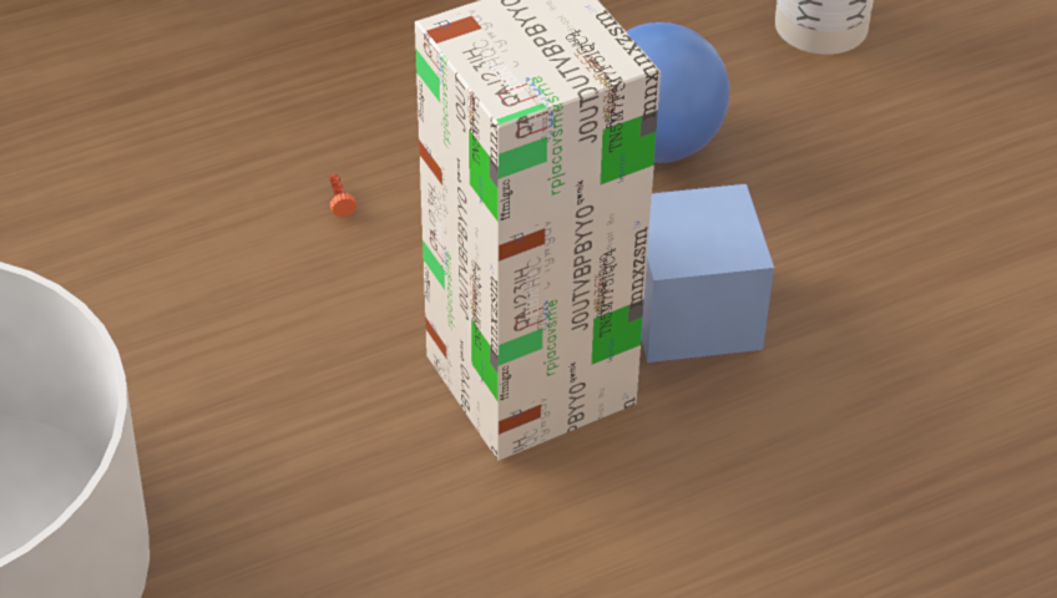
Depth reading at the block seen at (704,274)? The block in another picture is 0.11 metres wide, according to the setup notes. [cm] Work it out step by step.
True span ≈ 5.5 cm
Edge pixels: (646, 278), (772, 265)
Span in the image = √((772 − 646)² + (278 − 265)²) = 127 px
Focal length ≈ 2130 px
Distance from the camera = focal length × true span ÷ span in the image = 2130 × 5.5 ÷ 127 = 92.2 cm
